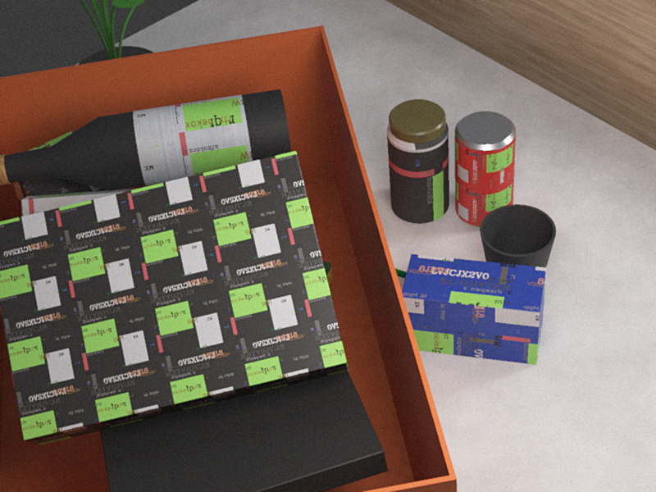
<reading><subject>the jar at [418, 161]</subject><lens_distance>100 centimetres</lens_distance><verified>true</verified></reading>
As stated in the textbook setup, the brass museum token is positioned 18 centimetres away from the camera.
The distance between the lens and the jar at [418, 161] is 100 centimetres.
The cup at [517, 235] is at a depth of 99 centimetres.
